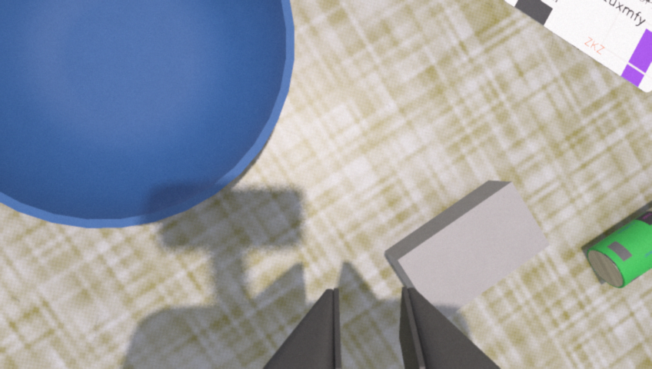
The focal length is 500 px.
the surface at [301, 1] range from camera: 21.5 cm.
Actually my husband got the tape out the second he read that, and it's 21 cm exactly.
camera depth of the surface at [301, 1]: 21 cm.
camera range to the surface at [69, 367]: 20.3 cm.
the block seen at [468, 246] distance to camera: 20.1 cm.
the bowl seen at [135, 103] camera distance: 19.9 cm.
